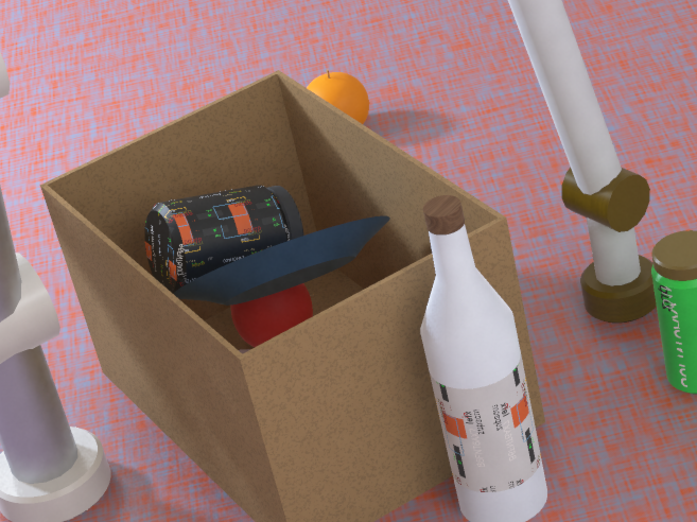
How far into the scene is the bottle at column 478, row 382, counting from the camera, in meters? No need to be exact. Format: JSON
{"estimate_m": 1.7}
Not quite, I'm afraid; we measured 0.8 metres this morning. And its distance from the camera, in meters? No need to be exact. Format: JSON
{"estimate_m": 0.8}
